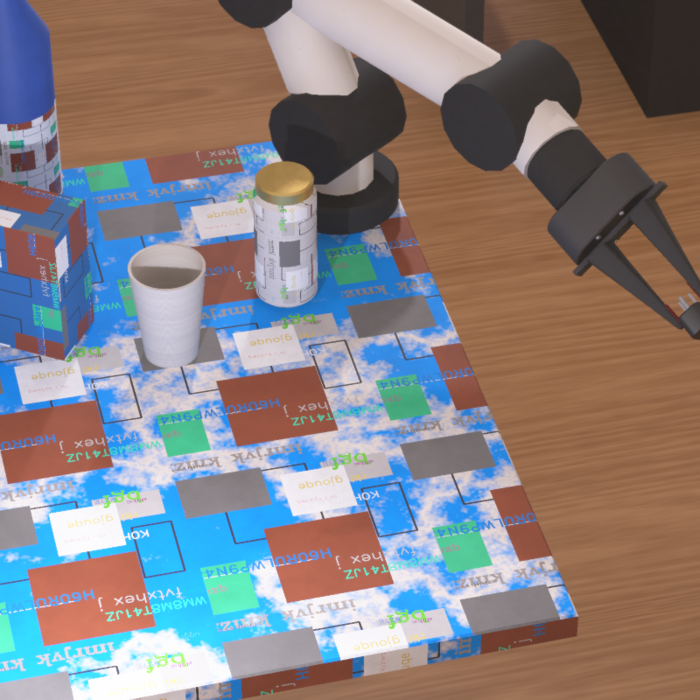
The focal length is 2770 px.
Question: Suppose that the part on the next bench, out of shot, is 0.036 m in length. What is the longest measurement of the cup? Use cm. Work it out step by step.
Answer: Distance ~ 273.6 cm
Edge pixels: (166, 243), (166, 367)
Apparent span = 367 - 243 = 124 px
Actual span = distance * apparent span / focal length = 273.6 * 124 / 2770 = 12.2 cm
